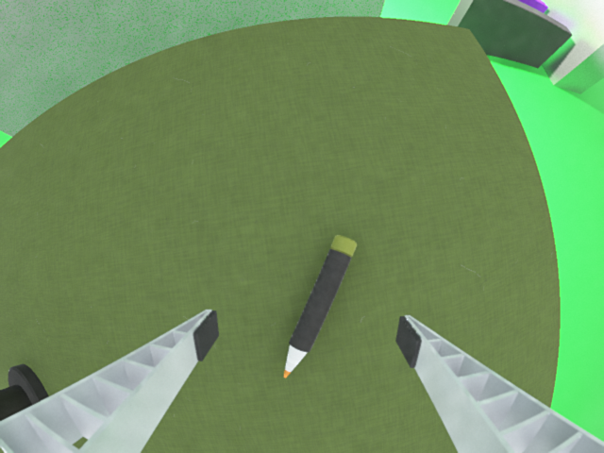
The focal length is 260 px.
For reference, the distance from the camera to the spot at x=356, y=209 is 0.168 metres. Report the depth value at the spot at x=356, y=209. 0.168 metres
